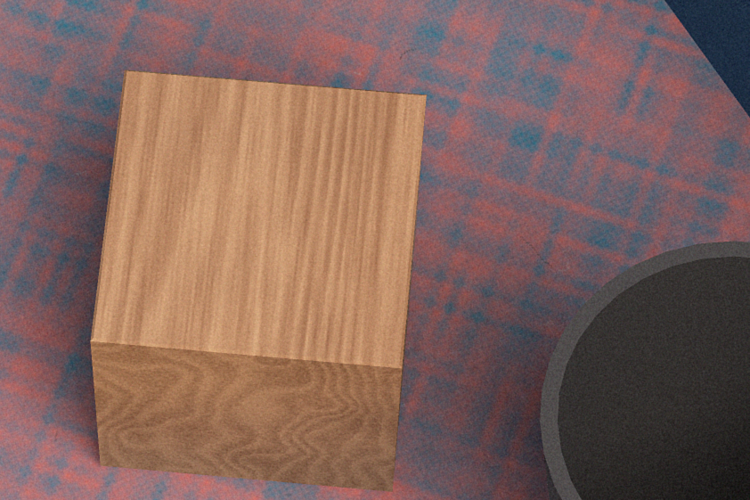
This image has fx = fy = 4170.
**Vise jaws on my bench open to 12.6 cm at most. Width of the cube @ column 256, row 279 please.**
The cube @ column 256, row 279 has a width of 5.7 cm.

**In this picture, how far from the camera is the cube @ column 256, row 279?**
Along the camera's viewing axis, the cube @ column 256, row 279 is 76.6 cm out.

